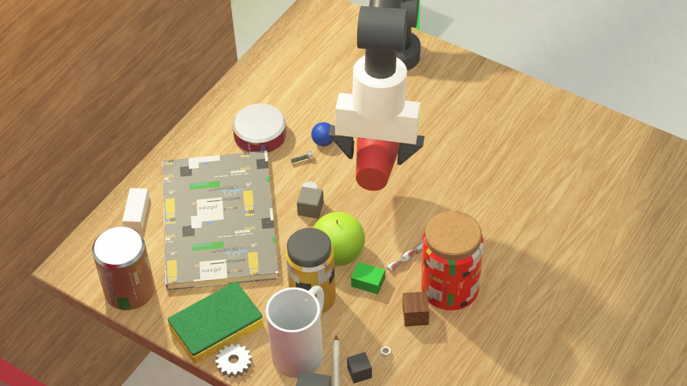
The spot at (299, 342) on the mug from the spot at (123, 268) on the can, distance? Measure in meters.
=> 0.27
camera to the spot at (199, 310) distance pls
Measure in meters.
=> 1.85
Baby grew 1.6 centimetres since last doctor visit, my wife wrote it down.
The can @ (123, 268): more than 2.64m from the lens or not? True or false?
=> False.
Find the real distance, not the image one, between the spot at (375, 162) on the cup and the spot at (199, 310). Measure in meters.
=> 0.33
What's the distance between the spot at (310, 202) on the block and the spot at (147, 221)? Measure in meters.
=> 0.25
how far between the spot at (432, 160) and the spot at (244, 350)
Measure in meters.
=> 0.45
